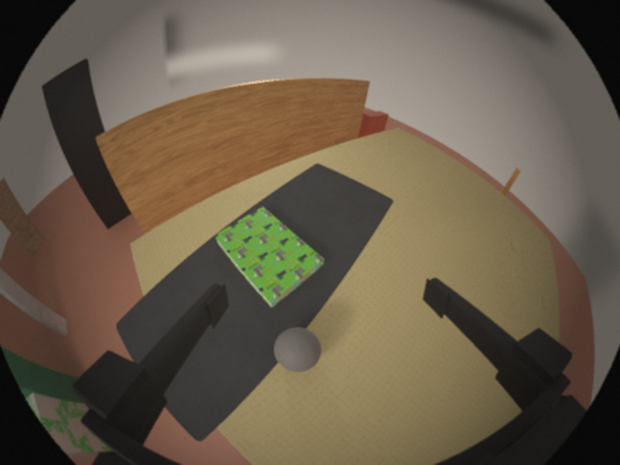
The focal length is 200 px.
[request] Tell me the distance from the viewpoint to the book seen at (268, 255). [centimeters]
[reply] 36.7 cm
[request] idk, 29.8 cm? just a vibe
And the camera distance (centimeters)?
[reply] 36.7 cm
